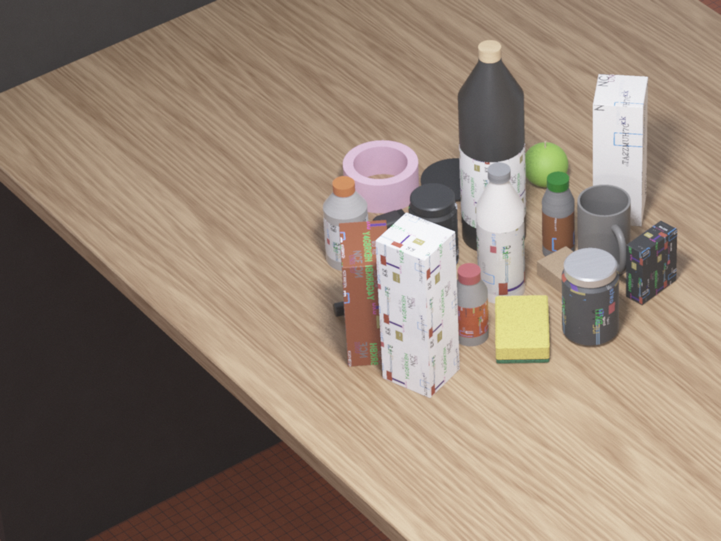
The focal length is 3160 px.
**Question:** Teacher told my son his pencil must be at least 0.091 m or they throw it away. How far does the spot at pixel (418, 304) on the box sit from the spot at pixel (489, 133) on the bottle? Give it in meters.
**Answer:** 0.31

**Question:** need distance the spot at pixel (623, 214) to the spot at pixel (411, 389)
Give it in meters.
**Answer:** 0.38

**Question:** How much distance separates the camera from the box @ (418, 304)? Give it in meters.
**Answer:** 3.98

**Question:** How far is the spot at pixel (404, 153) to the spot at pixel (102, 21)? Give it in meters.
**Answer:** 0.57

